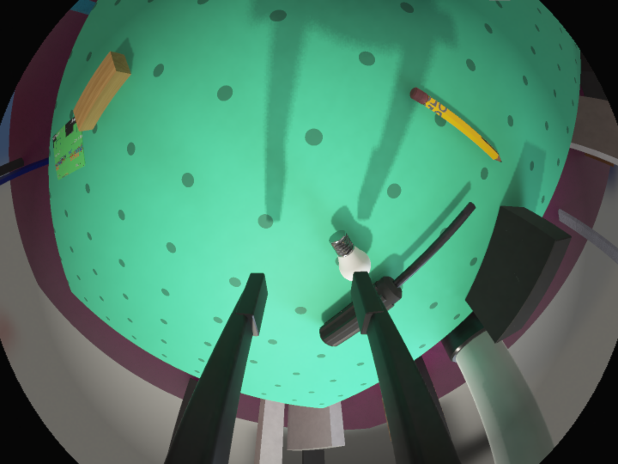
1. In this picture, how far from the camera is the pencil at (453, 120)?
about 9 cm
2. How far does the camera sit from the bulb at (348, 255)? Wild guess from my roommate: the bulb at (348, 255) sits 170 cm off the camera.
about 11.9 cm
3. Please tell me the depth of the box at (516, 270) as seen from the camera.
about 10.2 cm
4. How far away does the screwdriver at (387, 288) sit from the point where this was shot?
about 13 cm
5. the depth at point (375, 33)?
about 7.4 cm
